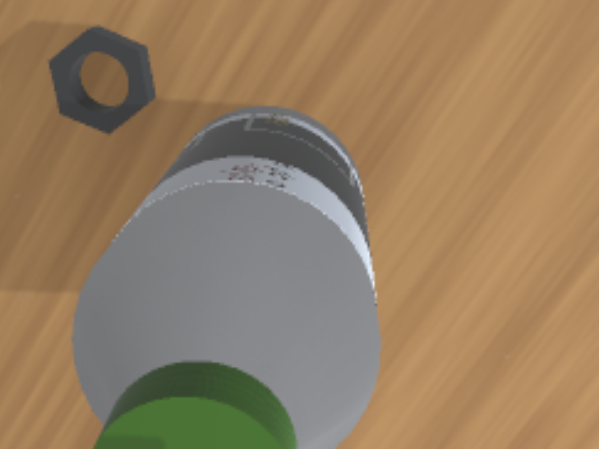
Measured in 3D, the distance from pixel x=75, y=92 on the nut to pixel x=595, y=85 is 15.4 cm.
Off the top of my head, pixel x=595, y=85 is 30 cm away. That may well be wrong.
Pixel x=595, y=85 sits 29.9 cm from the camera.
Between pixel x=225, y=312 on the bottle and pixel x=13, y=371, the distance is 18.8 cm.
